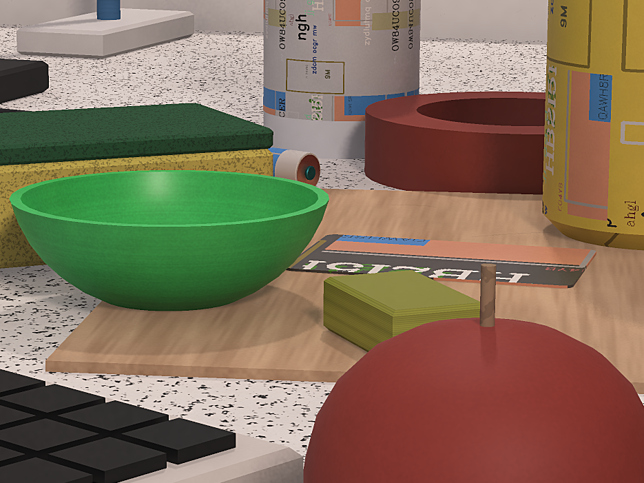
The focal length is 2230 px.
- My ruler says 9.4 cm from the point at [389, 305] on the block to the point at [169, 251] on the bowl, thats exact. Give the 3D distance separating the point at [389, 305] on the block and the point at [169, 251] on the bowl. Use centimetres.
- 9.4 cm
